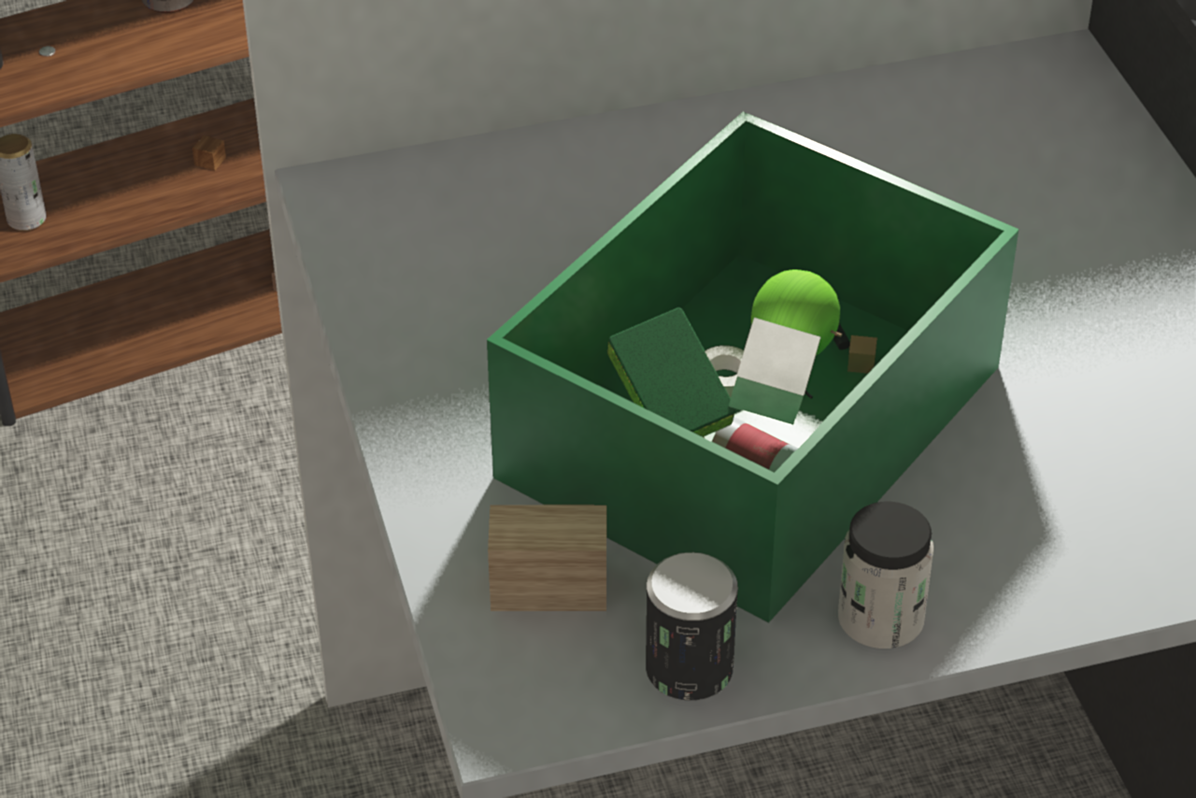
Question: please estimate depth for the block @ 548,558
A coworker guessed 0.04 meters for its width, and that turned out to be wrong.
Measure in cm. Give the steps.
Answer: Real size ≈ 9.9 cm
Edge pixels: (489, 558), (605, 558)
Size in the image = 605 - 489 = 116 px
Focal length ≈ 2550 px
Distance = focal length * real size / size in the image = 2550 * 9.9 / 116 = 217.6 cm
